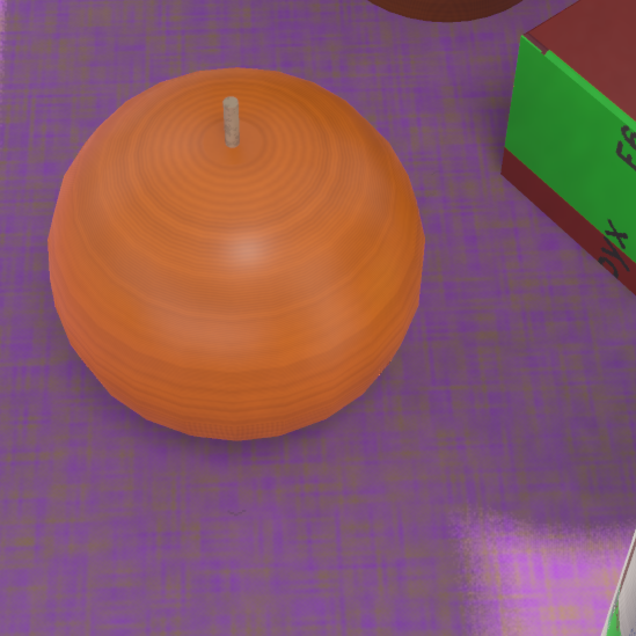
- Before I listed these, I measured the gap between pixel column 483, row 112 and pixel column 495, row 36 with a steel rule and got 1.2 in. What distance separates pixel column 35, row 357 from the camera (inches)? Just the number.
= 17.6
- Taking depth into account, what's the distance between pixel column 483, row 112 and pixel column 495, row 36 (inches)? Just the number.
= 1.2
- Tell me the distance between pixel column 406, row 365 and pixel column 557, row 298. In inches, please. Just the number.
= 1.8
